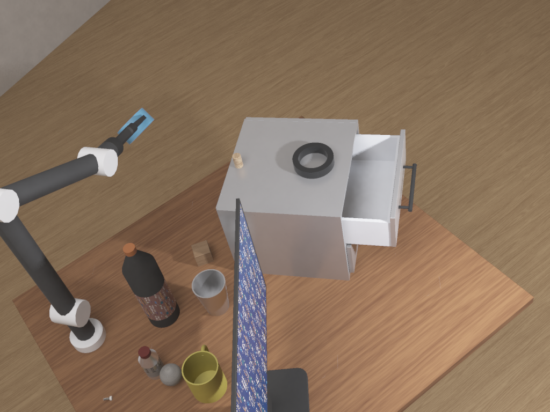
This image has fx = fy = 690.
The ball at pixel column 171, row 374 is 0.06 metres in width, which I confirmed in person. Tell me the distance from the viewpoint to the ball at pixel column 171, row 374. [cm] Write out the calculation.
Actual span ≈ 6.0 cm (given)
Opposite edges: (159, 374), (181, 374)
Span in the image = 181 − 159 = 22 px
Distance from the camera = focal length × actual span ÷ span in the image = 690 × 6.0 ÷ 22 = 188.2 cm
